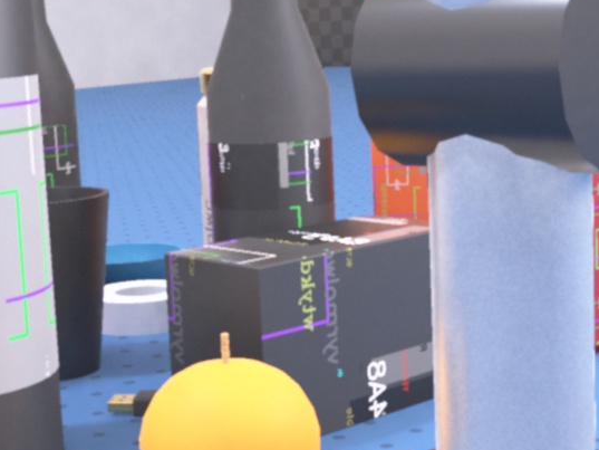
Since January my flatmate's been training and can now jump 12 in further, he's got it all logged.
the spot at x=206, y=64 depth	172.7 in.
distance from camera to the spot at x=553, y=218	14.5 in.
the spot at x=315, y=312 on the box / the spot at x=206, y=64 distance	153 in.
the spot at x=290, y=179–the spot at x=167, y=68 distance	144 in.
